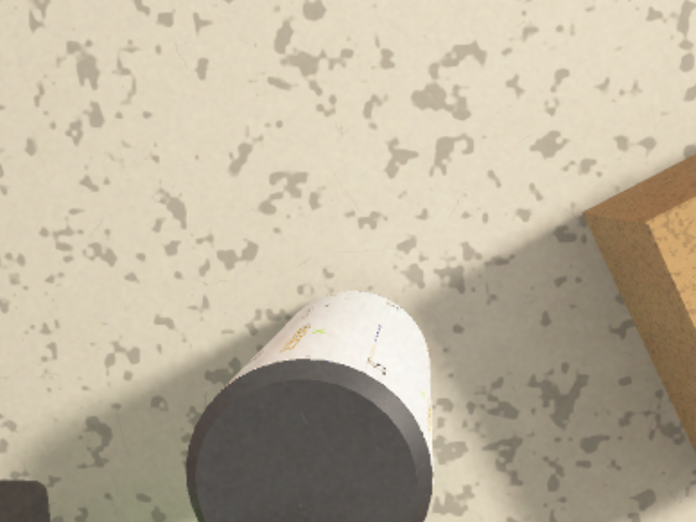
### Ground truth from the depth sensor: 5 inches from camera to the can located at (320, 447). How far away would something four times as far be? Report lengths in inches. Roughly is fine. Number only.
20

